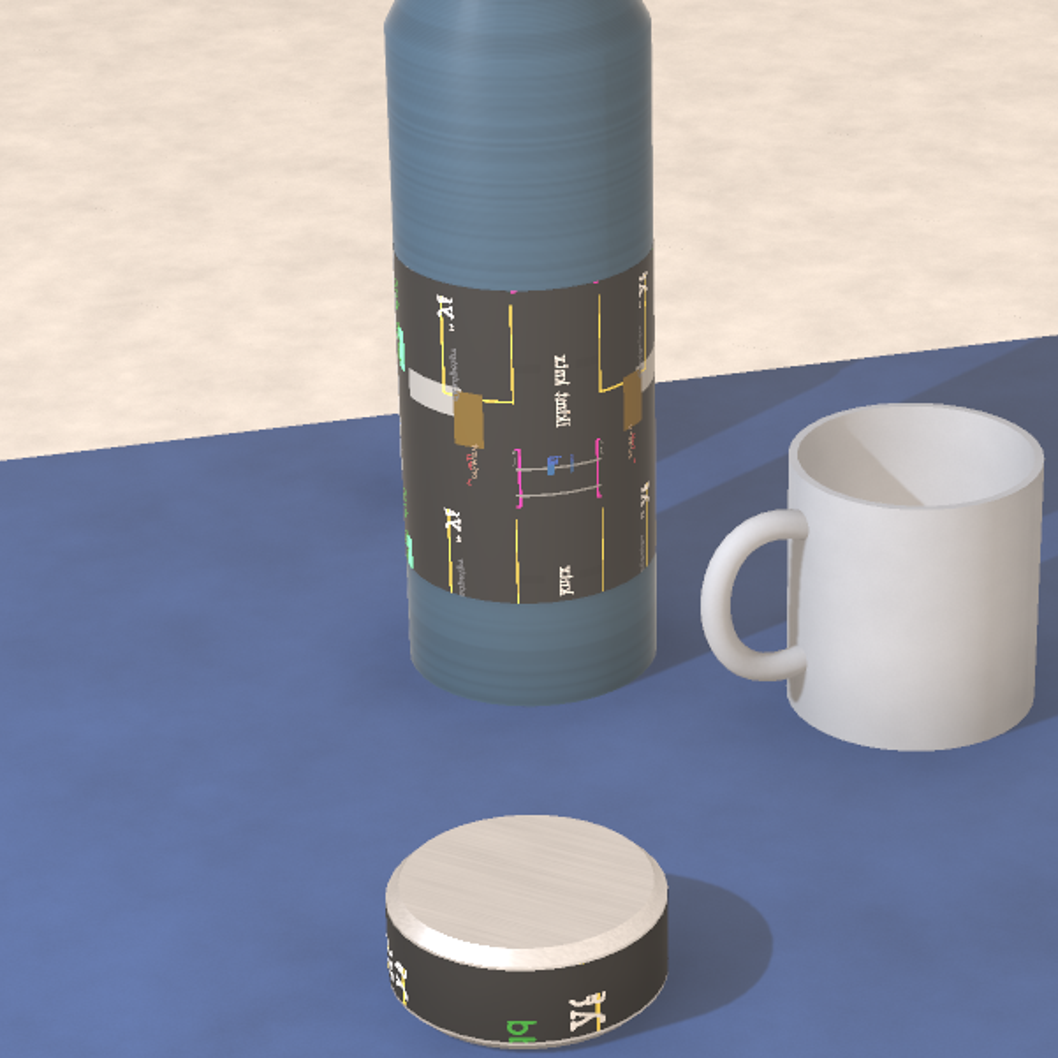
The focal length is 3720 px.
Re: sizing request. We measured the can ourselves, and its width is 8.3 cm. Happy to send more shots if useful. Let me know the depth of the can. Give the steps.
Actual size ≈ 8.3 cm, as given
Edge pixels: (388, 932), (668, 932)
Size in the image = 668 − 388 = 280 px
Distance = focal length × actual size ÷ size in the image = 3720 × 8.3 ÷ 280 = 110.3 cm
